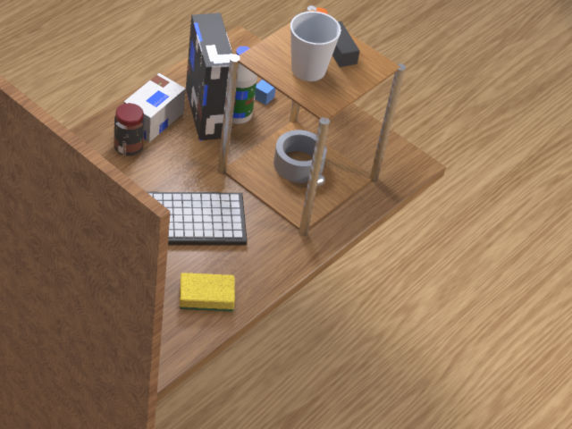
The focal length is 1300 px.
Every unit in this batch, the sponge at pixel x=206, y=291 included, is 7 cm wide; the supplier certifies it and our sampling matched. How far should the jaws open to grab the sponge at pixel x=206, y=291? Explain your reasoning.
Real size = 7.0 cm (your figure)
There's nothing to calculate: the width is 7.0 cm.
